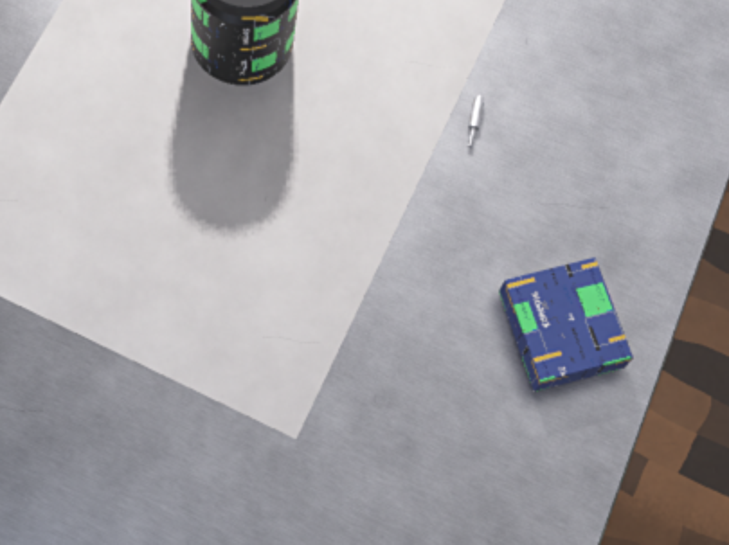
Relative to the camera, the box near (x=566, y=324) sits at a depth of 1.31 m.
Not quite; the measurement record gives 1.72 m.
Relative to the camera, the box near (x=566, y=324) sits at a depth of 1.72 m.
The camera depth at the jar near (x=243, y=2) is 1.71 m.
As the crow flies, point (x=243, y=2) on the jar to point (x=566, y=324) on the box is 0.46 m.
